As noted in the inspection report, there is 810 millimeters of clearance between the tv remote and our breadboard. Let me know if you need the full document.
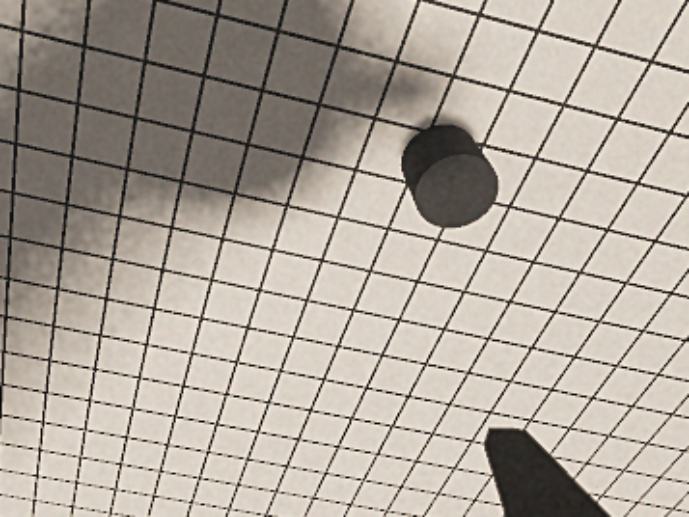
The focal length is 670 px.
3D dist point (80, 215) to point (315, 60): 82 millimeters
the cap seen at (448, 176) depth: 175 millimeters
